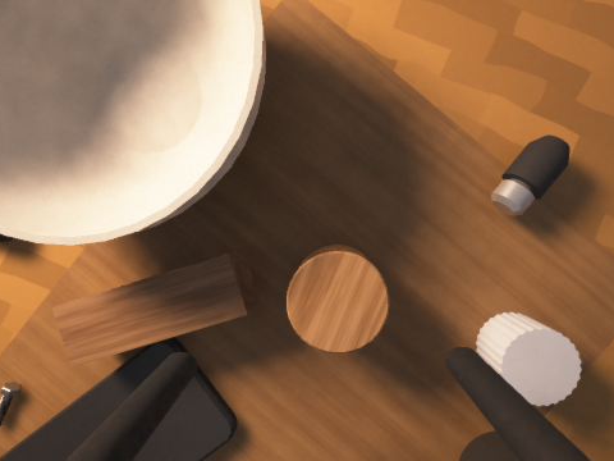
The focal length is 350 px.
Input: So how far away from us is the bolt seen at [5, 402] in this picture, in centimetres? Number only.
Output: 20.4
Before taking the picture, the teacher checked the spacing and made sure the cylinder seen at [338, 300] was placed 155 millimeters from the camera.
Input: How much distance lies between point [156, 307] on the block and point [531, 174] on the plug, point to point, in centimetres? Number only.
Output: 18.9
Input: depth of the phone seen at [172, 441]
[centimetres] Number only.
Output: 19.5
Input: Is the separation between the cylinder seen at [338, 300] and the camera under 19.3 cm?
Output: Yes
